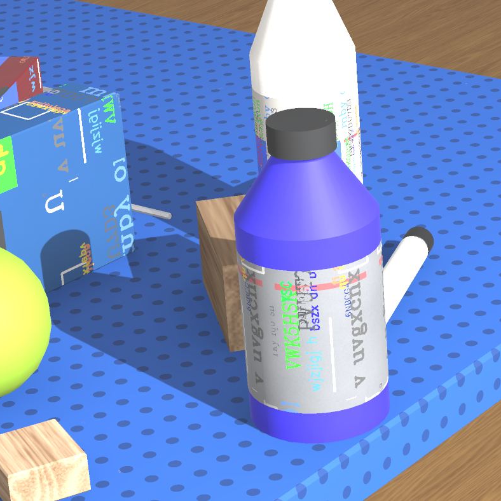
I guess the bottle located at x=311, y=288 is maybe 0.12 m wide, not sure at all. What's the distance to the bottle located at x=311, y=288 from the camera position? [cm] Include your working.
Actual span ≈ 6.3 cm
Edges: (239, 280), (382, 270)
Span in pixels = sqrt((382 - 239)^2 + (280 - 270)^2) = 143 px
Focal length ≈ 1970 px
Distance from the camera = focal length * actual span / span in pixels = 1970 * 6.3 / 143 = 86.8 cm
